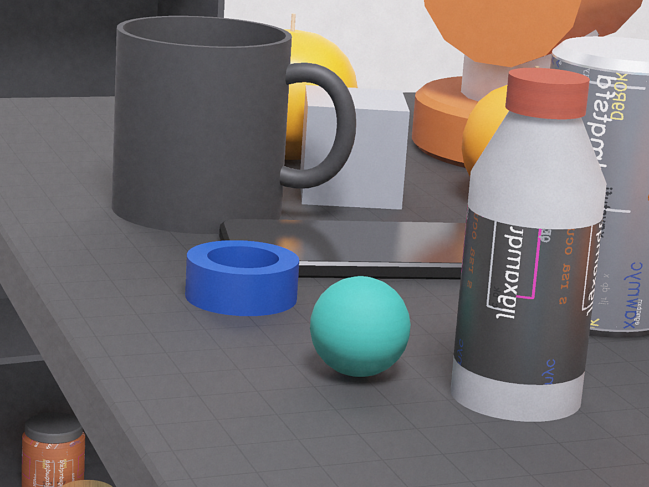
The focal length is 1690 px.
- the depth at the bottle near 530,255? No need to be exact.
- 62cm
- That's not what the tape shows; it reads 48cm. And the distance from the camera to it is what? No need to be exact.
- 48cm
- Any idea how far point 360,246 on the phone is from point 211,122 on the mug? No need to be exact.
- 7cm
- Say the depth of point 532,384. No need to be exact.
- 49cm
